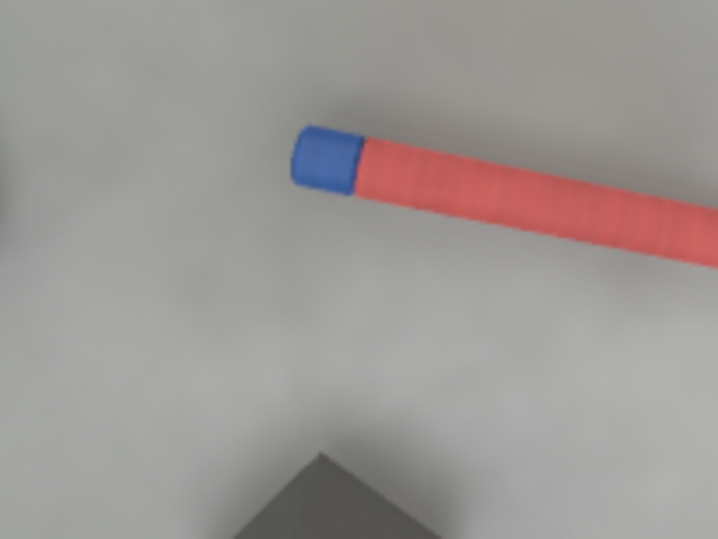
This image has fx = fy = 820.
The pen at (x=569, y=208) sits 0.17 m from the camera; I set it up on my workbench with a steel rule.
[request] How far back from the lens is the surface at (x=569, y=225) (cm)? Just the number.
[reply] 17.1
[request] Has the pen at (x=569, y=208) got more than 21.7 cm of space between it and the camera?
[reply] no
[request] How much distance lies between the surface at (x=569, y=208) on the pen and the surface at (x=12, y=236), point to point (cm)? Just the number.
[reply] 12.6
